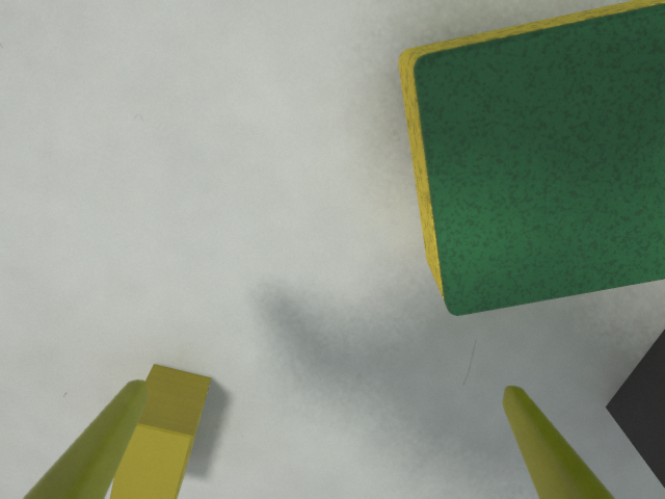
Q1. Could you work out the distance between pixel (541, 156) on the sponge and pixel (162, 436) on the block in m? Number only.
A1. 0.147

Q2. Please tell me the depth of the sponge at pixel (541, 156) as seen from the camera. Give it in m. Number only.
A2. 0.137

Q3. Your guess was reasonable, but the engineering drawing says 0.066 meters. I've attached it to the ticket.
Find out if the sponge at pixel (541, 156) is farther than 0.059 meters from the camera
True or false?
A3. True.

